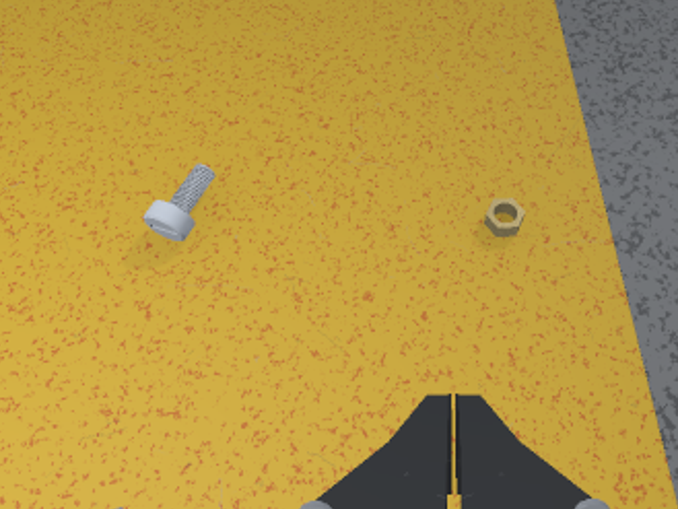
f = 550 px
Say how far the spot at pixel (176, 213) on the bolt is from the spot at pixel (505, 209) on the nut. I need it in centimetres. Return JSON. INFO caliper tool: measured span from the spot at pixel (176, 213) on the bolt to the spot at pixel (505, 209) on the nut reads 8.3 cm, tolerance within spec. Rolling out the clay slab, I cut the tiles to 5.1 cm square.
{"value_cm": 8.3}
